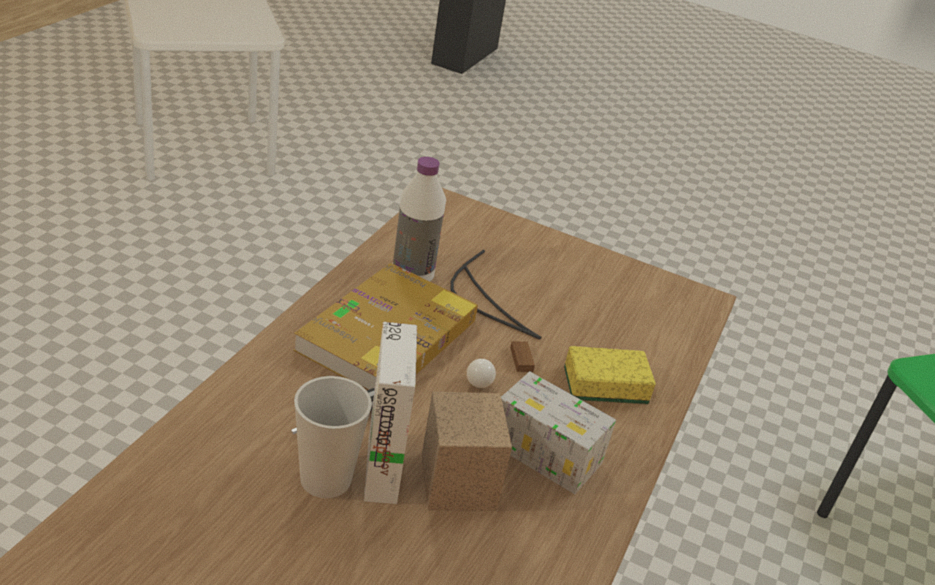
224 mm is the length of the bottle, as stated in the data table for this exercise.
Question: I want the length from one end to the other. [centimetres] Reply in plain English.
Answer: 22.4 centimetres.

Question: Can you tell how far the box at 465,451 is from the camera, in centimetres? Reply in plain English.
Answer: Depth: 134.6 centimetres.

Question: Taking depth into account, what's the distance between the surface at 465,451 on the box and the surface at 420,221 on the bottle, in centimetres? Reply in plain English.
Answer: I get 55.5 centimetres.

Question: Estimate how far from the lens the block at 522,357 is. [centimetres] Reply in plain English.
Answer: Depth: 169.9 centimetres.

